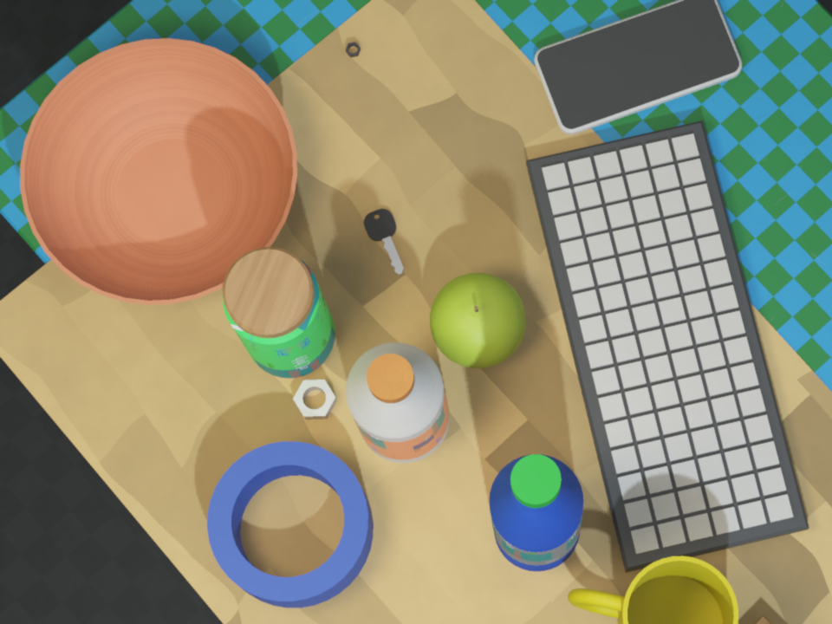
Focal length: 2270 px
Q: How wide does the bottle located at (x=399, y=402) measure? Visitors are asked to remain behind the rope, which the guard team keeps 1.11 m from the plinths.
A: About 0.06 m
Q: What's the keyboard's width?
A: About 0.13 m
